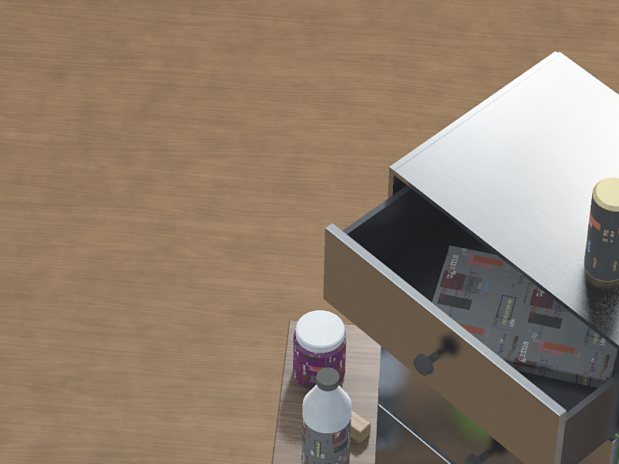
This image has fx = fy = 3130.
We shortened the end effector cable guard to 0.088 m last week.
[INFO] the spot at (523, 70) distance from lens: 5.97 m
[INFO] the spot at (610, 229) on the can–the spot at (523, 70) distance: 2.35 m
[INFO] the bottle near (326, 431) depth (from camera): 4.15 m
